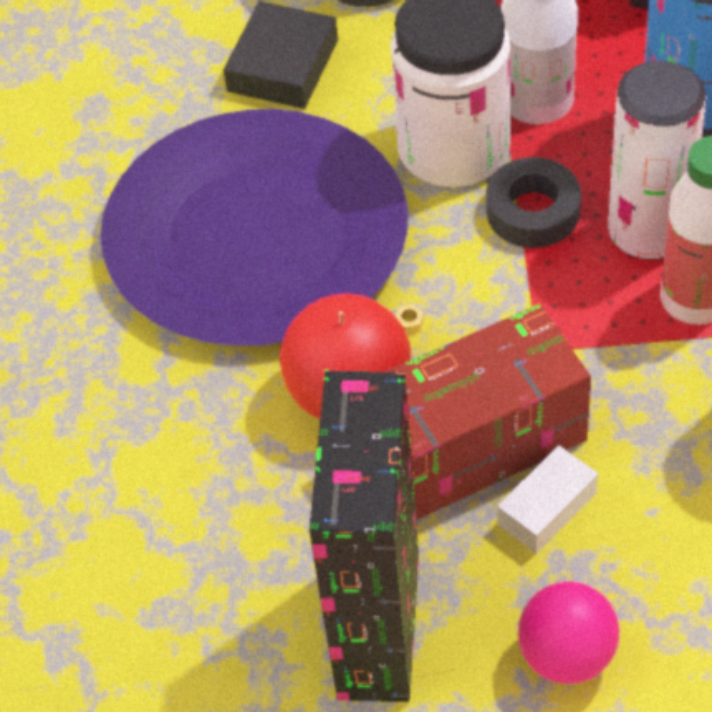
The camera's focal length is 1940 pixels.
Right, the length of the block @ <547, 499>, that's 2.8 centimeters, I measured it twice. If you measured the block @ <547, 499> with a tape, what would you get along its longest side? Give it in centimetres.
The longest visible dimension of the block @ <547, 499> is 2.8 cm.
